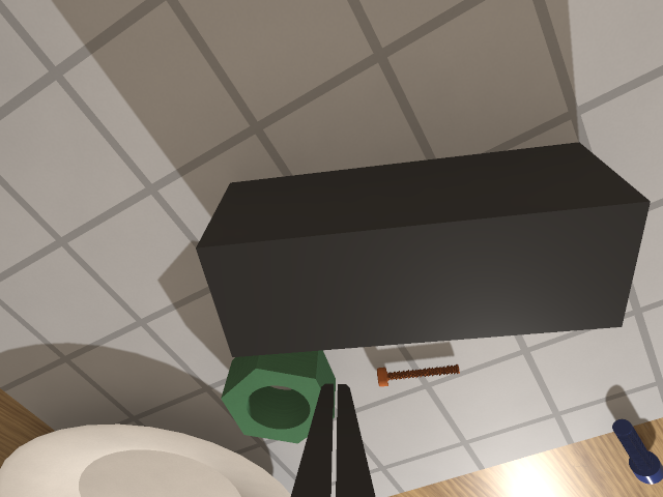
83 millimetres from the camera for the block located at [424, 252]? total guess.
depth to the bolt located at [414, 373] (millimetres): 195
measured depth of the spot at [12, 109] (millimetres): 148
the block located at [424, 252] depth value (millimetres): 122
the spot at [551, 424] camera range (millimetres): 215
